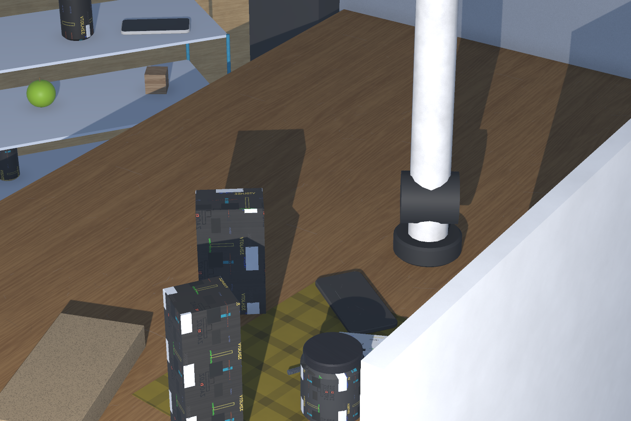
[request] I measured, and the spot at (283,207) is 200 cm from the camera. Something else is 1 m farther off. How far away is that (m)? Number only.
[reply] 3
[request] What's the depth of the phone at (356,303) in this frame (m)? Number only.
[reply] 1.77
